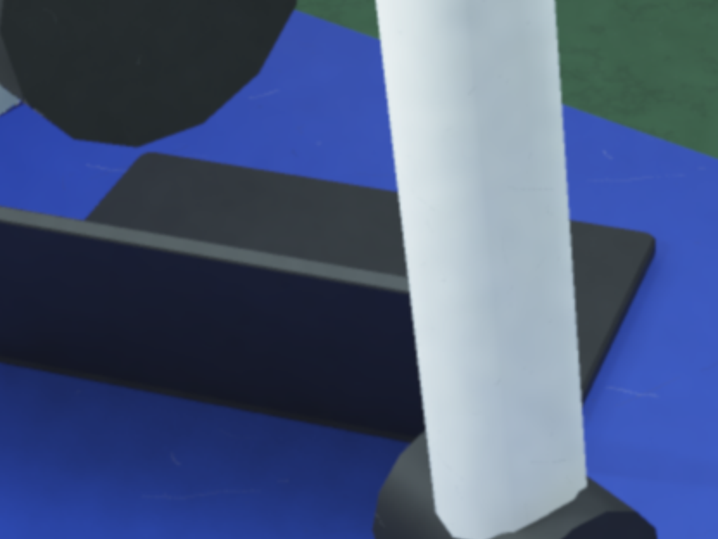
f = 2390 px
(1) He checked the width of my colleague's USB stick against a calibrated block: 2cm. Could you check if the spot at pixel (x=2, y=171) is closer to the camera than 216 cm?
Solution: Yes
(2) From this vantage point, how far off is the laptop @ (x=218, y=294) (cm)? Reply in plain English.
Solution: Around 109.5 cm.
